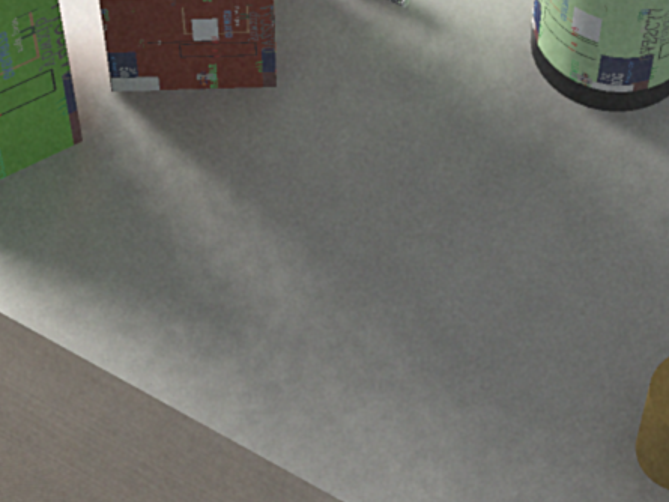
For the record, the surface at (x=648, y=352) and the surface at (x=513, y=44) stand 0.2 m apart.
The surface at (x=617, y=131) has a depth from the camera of 1.305 m.
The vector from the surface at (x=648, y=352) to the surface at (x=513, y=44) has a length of 0.2 m.
